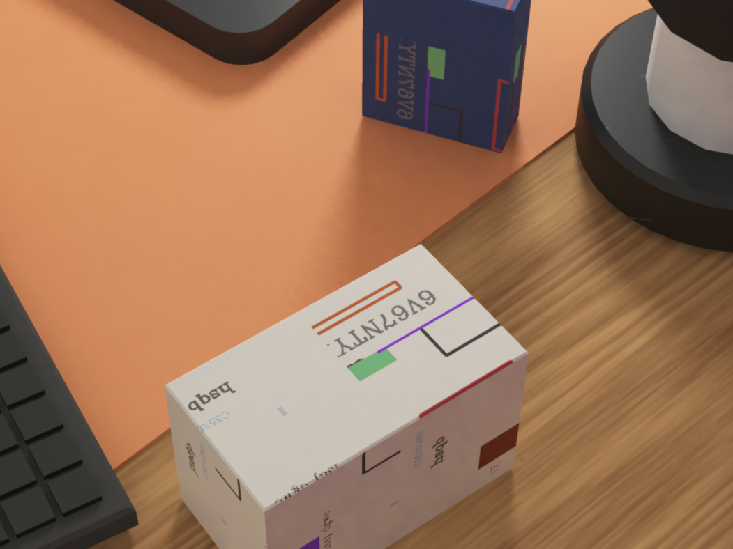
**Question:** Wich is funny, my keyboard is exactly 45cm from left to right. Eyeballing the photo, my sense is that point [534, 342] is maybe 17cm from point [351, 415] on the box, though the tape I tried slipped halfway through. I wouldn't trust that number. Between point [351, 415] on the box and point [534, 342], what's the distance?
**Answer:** about 14.3cm

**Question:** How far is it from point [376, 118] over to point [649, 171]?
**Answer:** about 13.8cm

